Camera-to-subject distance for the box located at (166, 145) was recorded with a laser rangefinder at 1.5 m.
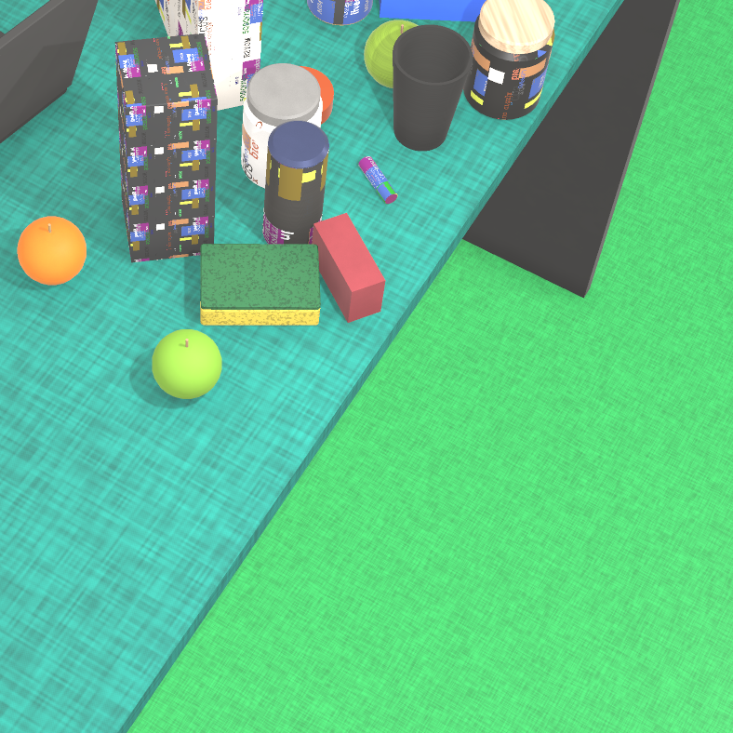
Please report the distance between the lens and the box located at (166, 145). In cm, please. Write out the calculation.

Distance from the camera = 150.0 cm (given)
So the depth is 150.0 cm.
